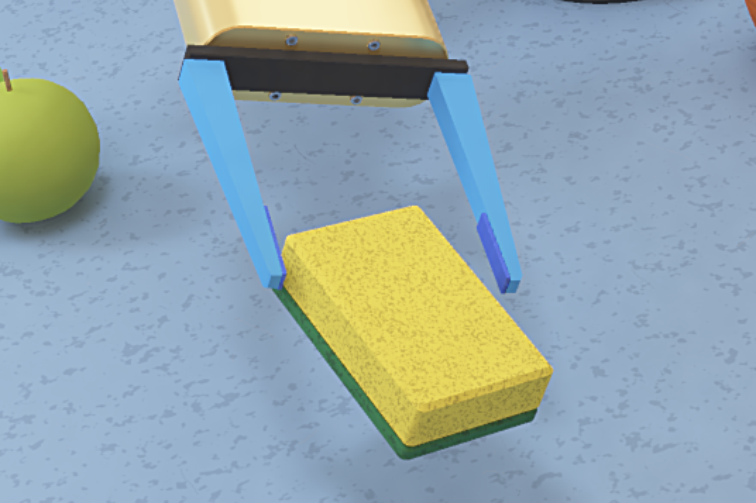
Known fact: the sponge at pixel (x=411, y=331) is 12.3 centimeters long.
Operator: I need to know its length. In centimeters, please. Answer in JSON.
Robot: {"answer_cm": 12.3}
